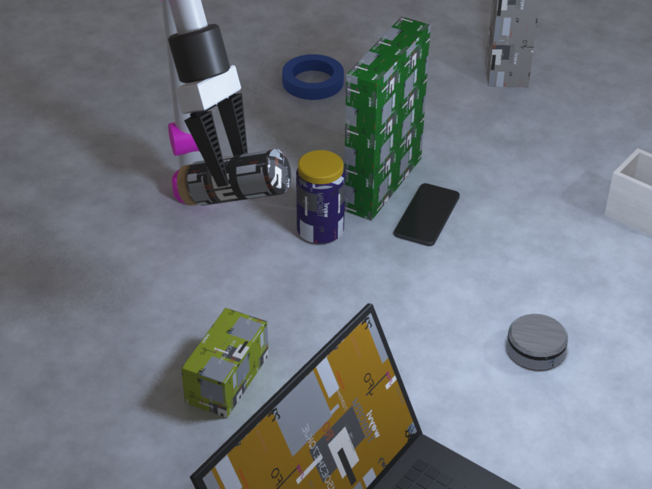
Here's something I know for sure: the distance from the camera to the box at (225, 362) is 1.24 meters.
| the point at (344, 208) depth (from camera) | 1.49 meters |
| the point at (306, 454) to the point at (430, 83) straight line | 0.74 meters |
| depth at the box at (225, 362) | 1.24 meters |
